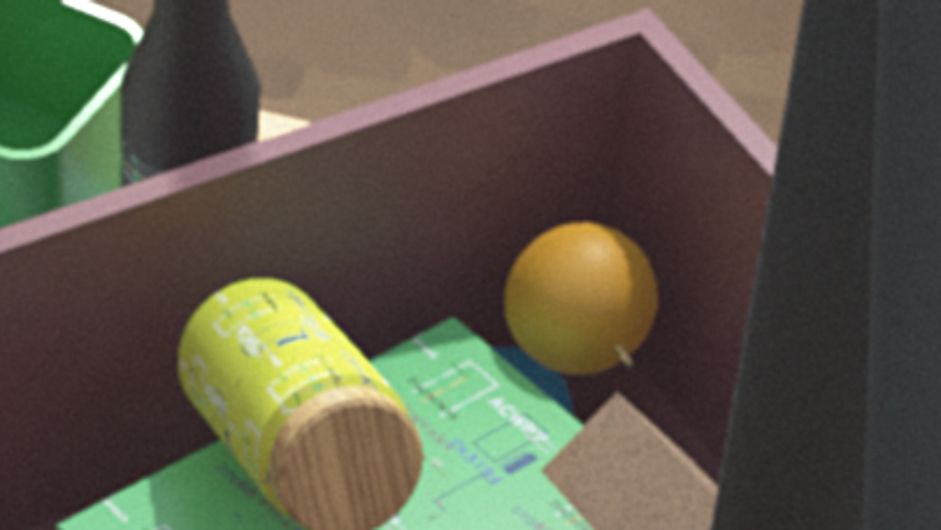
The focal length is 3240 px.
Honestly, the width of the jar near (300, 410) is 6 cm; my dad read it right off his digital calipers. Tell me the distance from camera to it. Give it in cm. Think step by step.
Physical size = 6.0 cm (your figure)
Opposite edges: (241, 462), (358, 356)
Size in pixels = sqrt((358 - 241)**2 + (462 - 356)**2) = 158 px
Distance from the camera = focal length * physical size / size in pixels = 3240 * 6.0 / 158 = 123.0 cm
